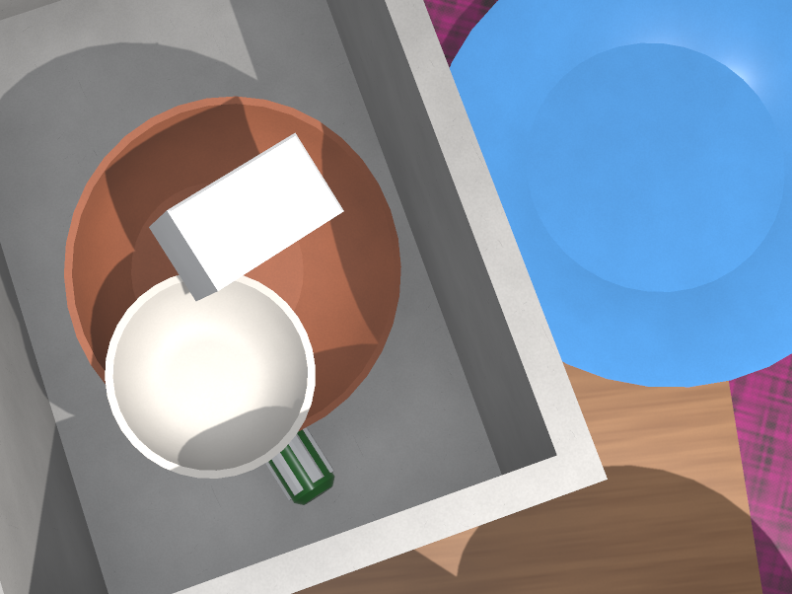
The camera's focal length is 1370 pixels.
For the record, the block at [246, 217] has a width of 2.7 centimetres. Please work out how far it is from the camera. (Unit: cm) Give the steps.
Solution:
Actual size = 2.7 cm, as given
Opposite edges: (220, 177), (270, 257)
Apparent size = √((270 − 220)² + (257 − 177)²) = 94 px
Depth = focal length × actual size ÷ apparent size = 1370 × 2.7 ÷ 94 = 39.4 cm
